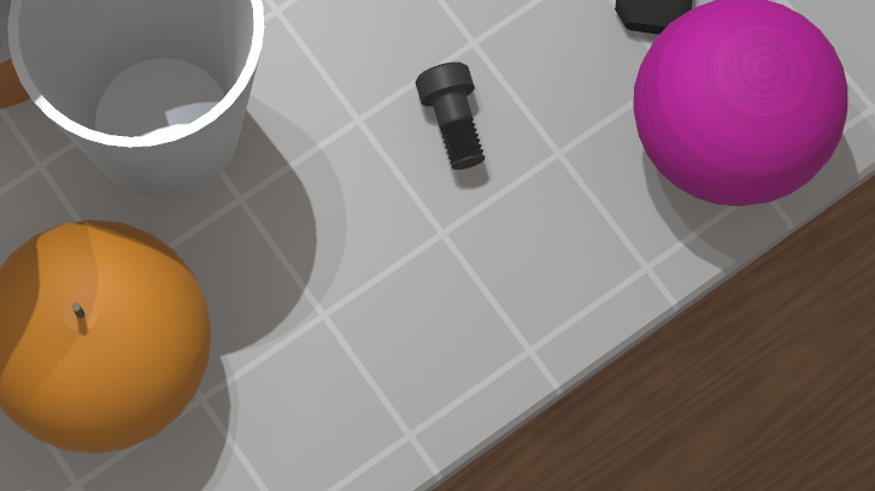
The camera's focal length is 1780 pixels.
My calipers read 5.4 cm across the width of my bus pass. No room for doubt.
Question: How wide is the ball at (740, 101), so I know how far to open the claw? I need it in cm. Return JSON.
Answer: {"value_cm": 6.5}

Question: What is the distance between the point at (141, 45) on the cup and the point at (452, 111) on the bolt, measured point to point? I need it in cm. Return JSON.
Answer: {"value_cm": 10.6}

